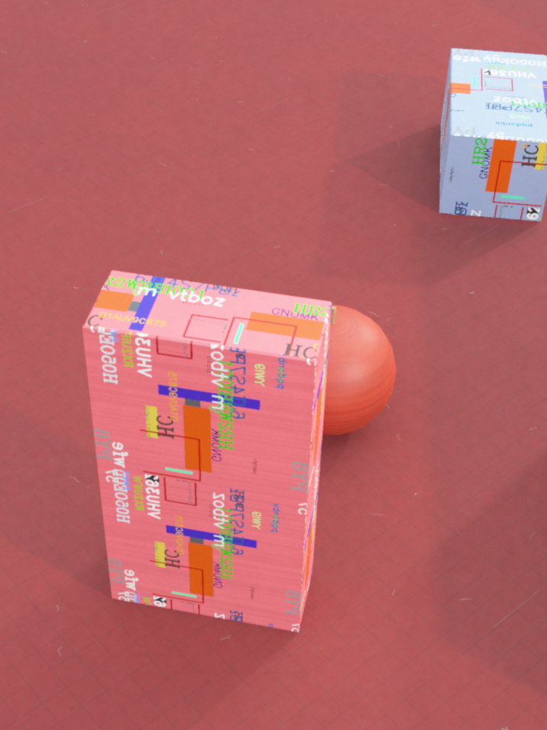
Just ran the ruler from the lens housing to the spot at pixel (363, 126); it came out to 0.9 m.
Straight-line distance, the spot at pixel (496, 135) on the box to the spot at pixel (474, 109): 0.035 m.
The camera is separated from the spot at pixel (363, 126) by 0.9 m.
